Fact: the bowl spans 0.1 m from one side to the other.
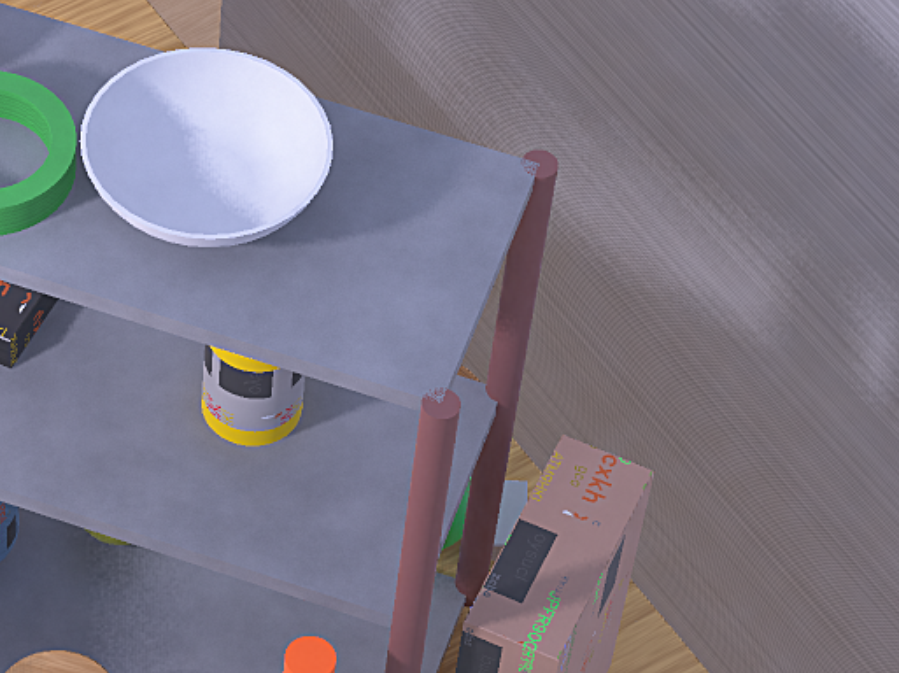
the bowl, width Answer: 0.1 m
